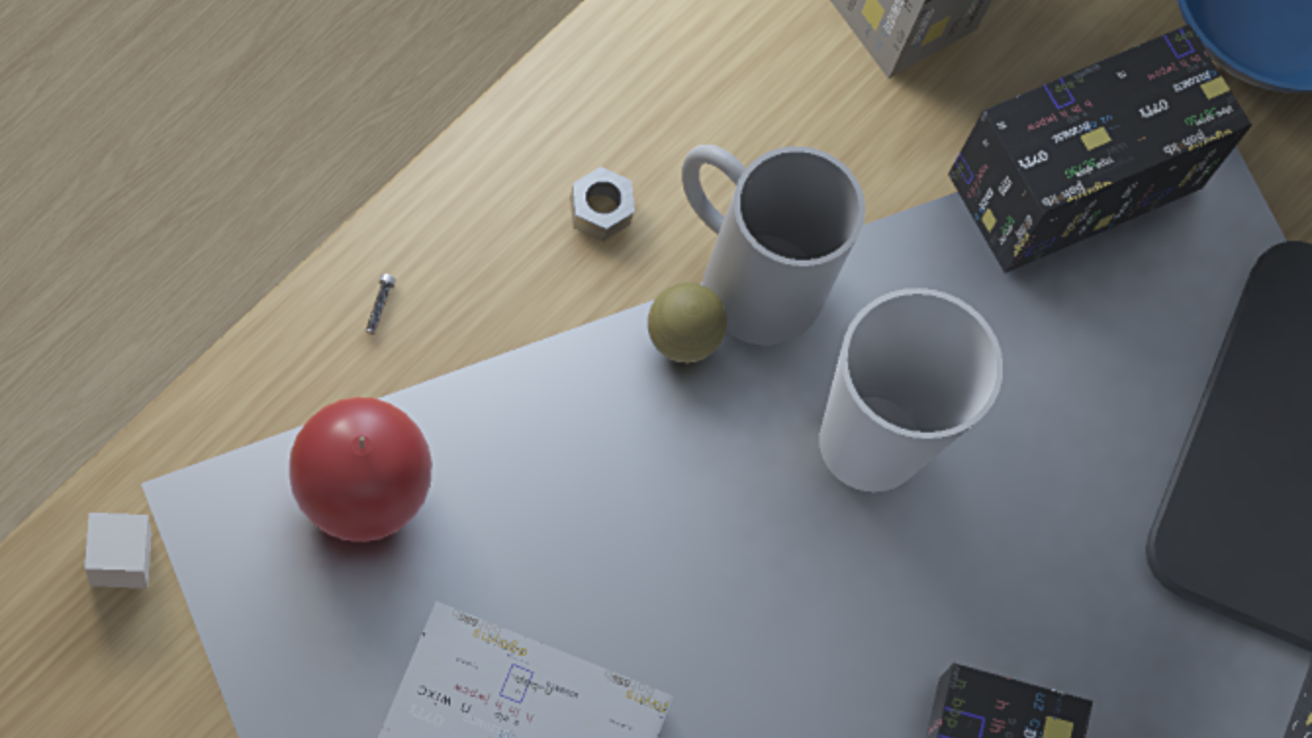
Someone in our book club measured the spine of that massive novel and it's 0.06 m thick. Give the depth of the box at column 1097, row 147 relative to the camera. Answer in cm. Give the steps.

Physical size ~ 8.7 cm
Endpoints: (1068, 76), (1129, 218)
Size in pixels = sqrt((1129 - 1068)**2 + (218 - 76)**2) = 155 px
Focal length ~ 2390 px
Depth = focal length * physical size / size in pixels = 2390 * 8.7 / 155 = 134.1 cm
